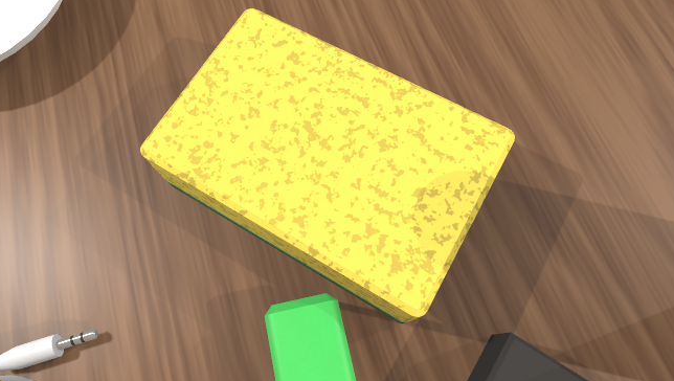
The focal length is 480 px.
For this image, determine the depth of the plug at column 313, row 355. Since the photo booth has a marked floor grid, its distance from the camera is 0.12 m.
0.12 m
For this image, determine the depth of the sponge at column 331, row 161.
0.127 m
